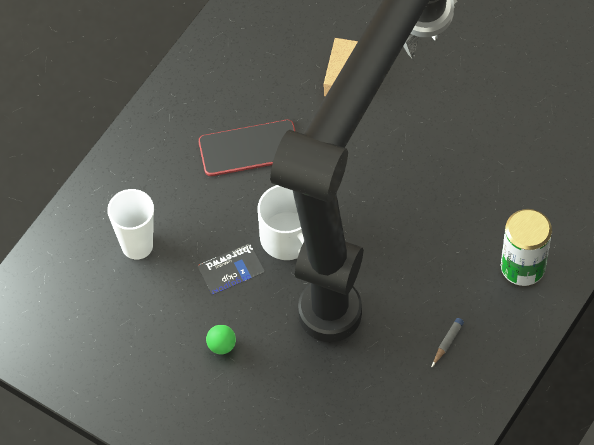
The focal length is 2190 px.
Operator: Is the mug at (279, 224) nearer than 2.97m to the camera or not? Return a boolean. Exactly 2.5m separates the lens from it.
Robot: True
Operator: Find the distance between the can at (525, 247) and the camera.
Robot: 2.38m.
